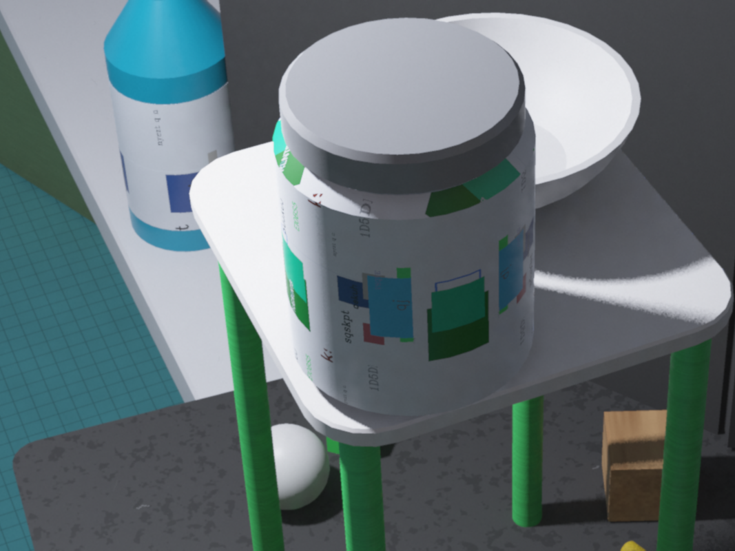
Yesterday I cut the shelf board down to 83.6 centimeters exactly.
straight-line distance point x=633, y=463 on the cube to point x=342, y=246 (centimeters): 34.4
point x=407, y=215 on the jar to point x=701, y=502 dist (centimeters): 39.8
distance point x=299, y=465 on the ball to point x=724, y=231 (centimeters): 21.9
